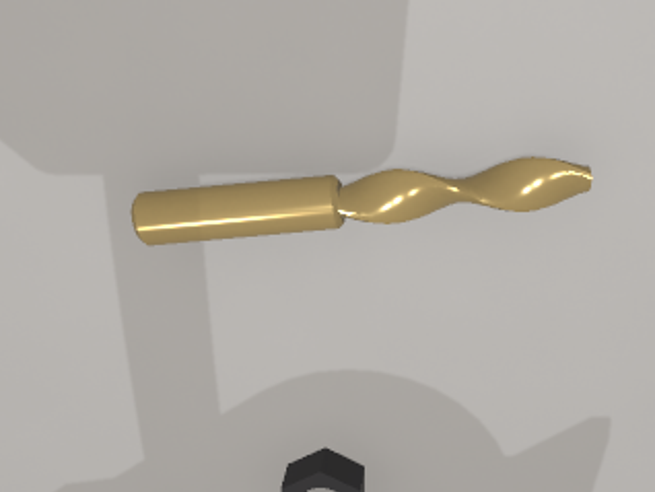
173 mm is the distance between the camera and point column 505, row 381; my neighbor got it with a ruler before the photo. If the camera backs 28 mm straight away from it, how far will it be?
201 mm

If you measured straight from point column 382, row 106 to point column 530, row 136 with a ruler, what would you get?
around 28 mm

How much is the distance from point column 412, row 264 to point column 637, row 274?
around 46 mm

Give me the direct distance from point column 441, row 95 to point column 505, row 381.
around 62 mm

